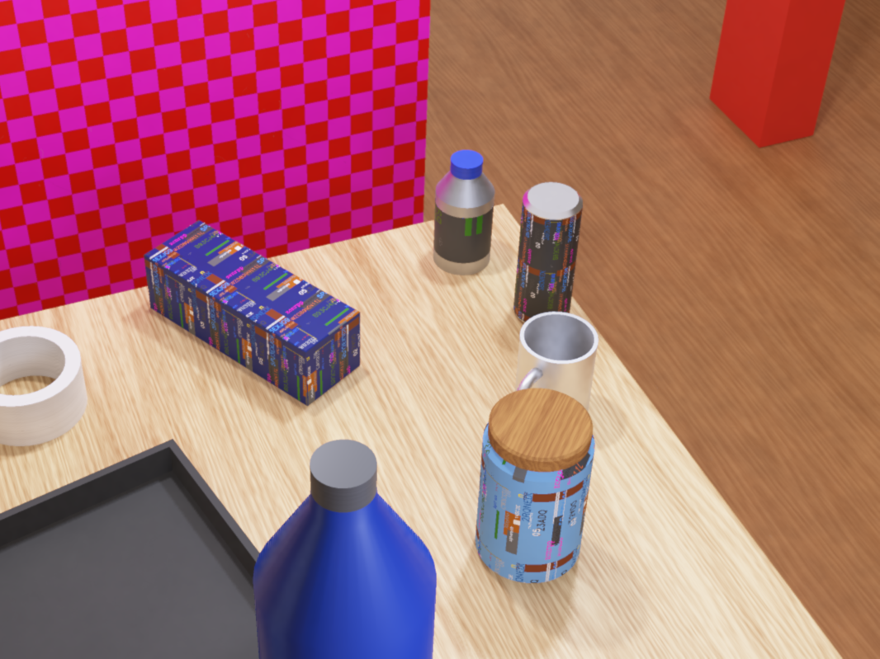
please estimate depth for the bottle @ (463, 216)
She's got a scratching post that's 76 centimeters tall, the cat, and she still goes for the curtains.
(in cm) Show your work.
True size ≈ 5.5 cm
Opposite edges: (435, 211), (493, 214)
Size in the image = √((493 − 435)² + (214 − 211)²) = 58 px
Focal length ≈ 1490 px
Depth = focal length × true size / size in the image = 1490 × 5.5 / 58 = 141.3 cm
